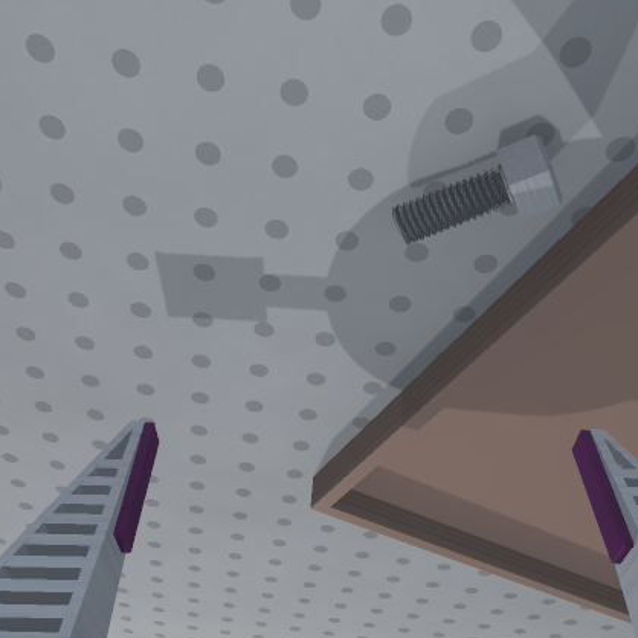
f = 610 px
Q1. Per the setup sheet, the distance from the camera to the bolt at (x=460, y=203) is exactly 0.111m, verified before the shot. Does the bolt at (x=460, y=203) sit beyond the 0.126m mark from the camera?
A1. no

